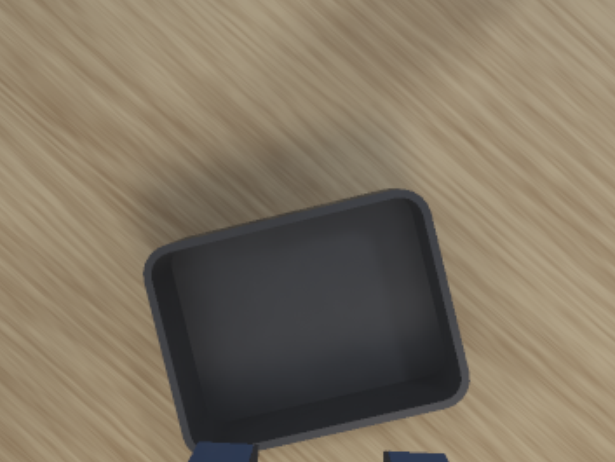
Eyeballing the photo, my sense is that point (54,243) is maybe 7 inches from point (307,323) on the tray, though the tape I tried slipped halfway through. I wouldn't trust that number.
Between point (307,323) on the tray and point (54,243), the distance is 6 inches.
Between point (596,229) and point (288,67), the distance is 8 inches.
